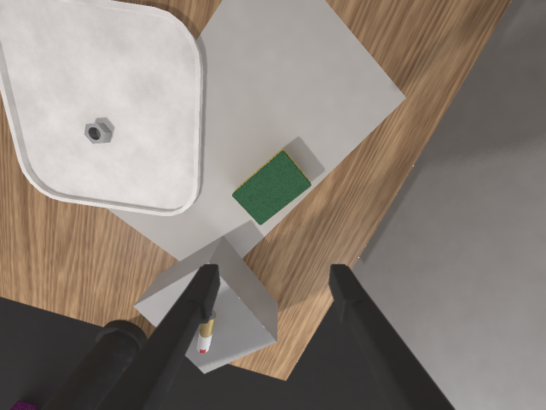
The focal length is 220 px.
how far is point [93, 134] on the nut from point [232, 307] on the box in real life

approximately 307 millimetres

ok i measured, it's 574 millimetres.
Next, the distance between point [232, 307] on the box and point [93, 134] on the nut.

574 millimetres

